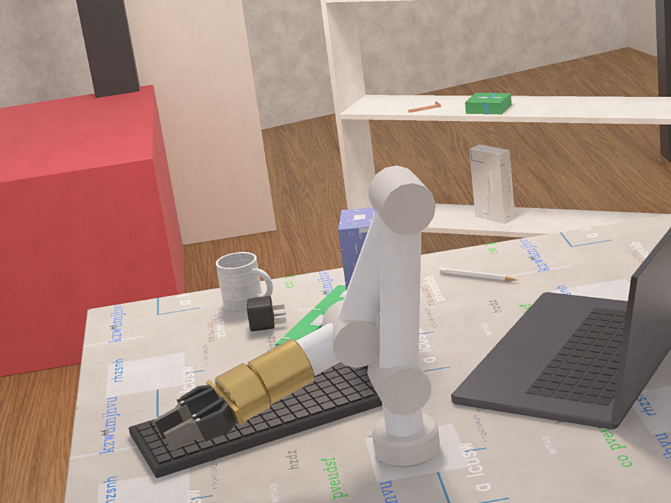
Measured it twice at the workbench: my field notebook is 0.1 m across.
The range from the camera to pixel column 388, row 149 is 4.8 m.
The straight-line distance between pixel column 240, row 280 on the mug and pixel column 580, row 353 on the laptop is 0.6 m.
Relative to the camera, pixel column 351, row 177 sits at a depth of 3.3 m.
